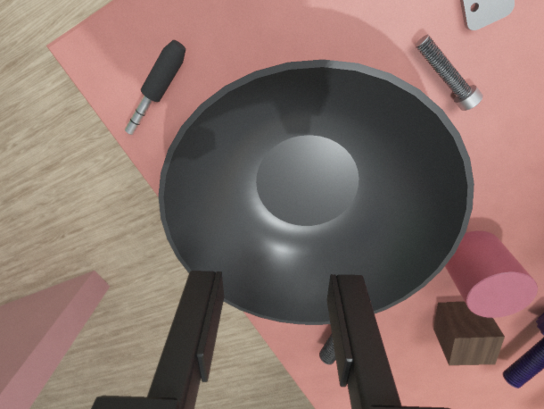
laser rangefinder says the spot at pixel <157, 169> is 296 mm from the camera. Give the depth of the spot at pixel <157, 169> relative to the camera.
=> 296 mm
